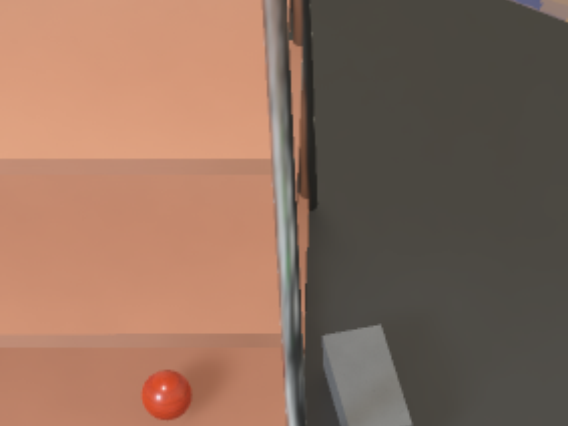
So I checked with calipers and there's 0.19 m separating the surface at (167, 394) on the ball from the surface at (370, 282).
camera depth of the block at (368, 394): 1.42 m.
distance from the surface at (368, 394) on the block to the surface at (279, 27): 0.38 m.
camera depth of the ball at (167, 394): 1.41 m.
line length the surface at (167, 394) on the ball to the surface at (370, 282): 0.19 m.
